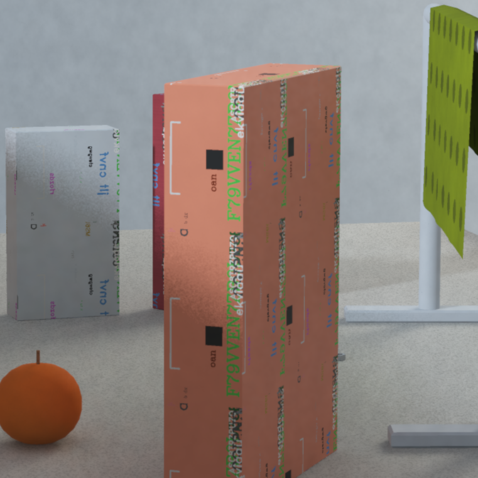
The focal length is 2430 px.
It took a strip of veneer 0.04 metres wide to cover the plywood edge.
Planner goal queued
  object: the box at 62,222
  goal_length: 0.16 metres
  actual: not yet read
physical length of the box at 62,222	0.18 metres.
